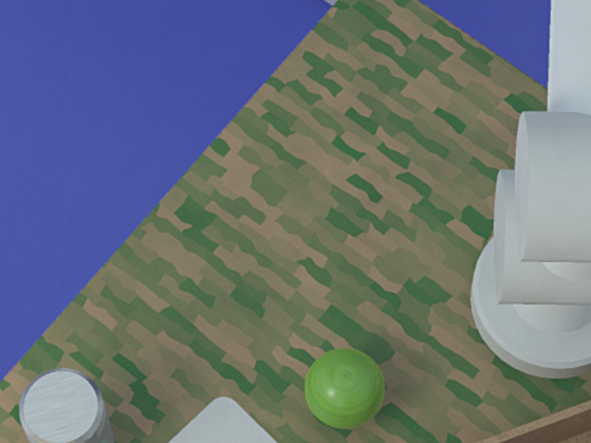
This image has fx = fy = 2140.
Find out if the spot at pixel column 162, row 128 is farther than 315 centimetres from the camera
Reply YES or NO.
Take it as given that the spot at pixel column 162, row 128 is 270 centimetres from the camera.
NO

